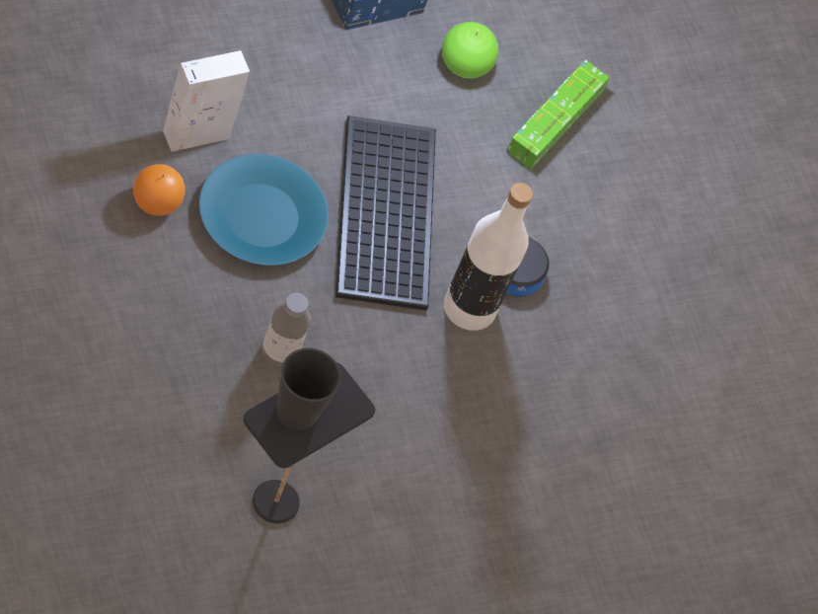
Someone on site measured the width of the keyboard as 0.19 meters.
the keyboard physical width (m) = 0.19
